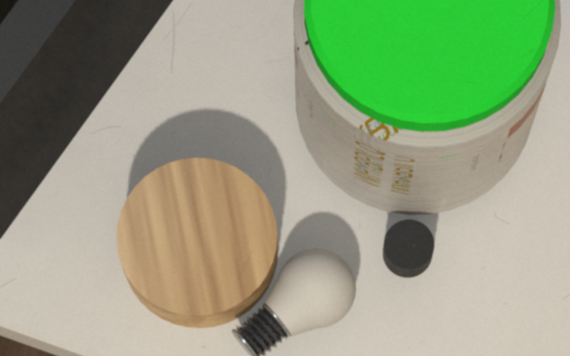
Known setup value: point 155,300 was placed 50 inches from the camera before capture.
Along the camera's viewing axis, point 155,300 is 50 inches out.
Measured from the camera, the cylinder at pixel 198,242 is 50 inches away.
